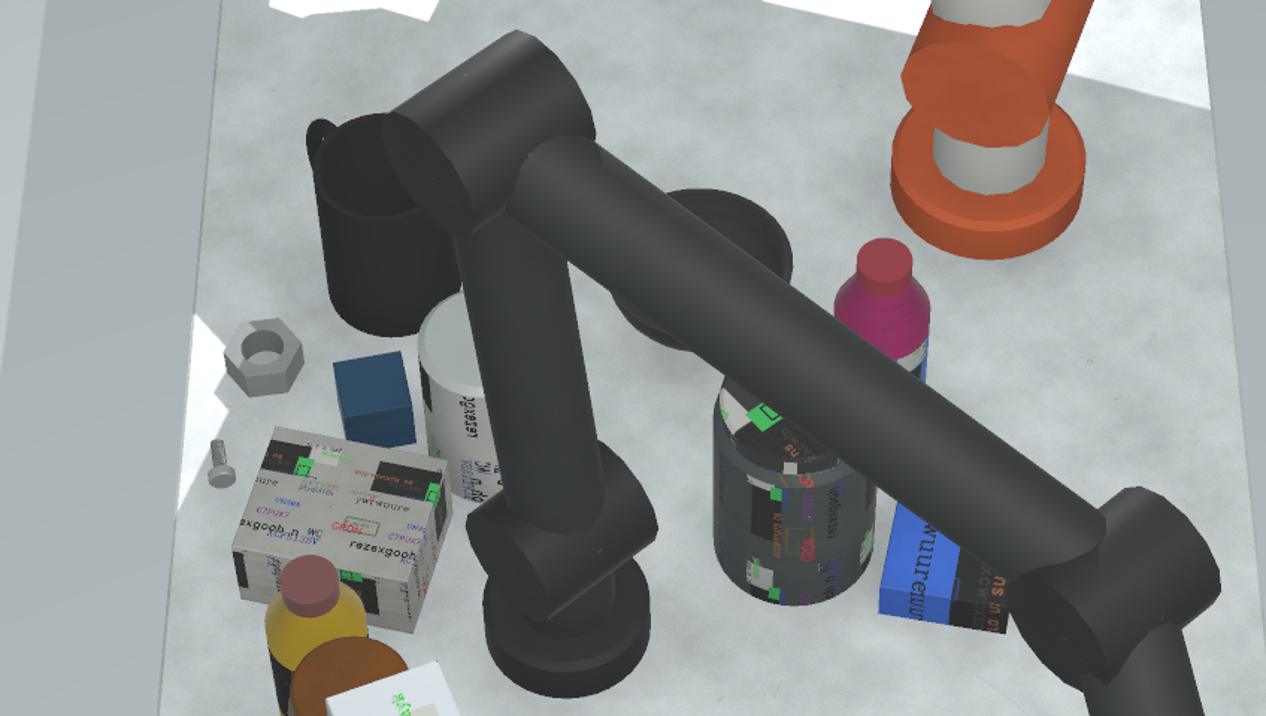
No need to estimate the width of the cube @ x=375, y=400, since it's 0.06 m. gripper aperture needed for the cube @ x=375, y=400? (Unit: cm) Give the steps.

Actual span ≈ 6.0 cm (as stated)
There's nothing to calculate: the width is 6.0 cm.
